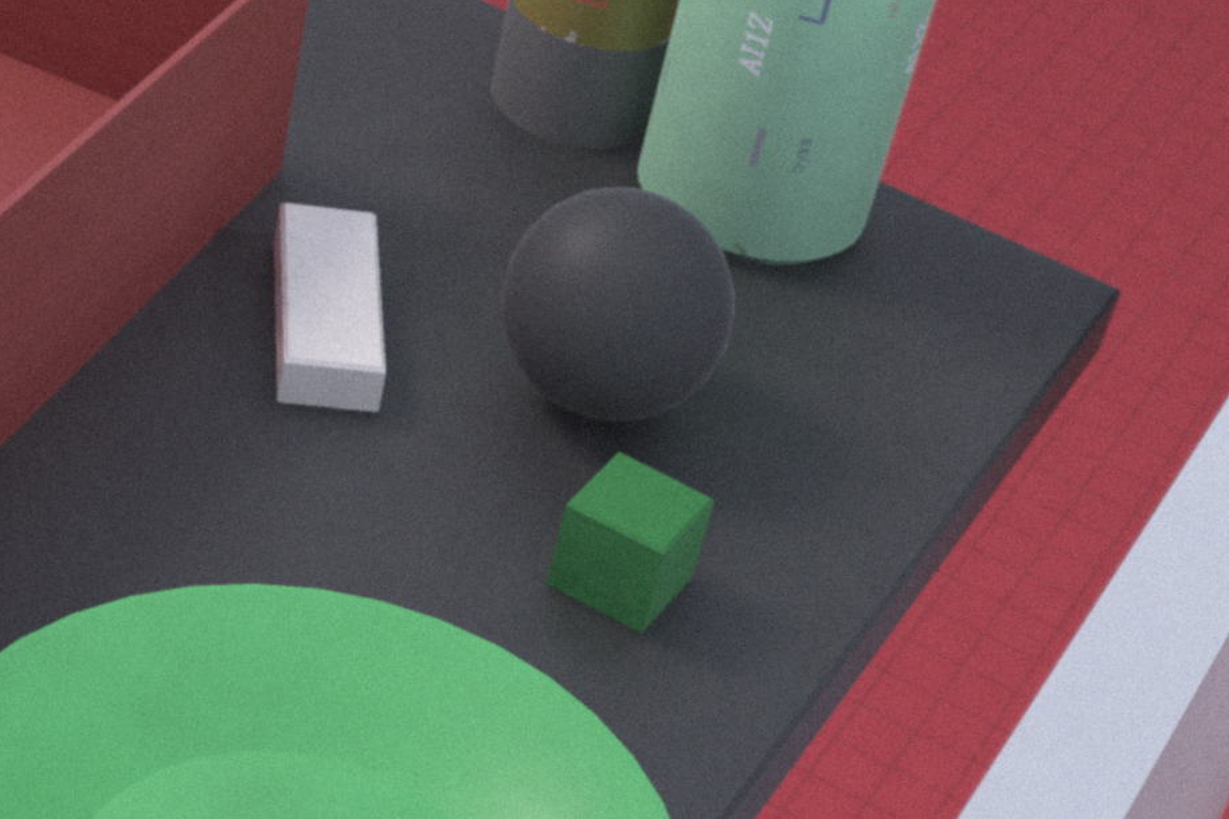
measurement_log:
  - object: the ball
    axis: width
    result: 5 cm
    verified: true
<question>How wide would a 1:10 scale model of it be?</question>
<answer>Going by the figure you gave, it's 0.5 cm.</answer>
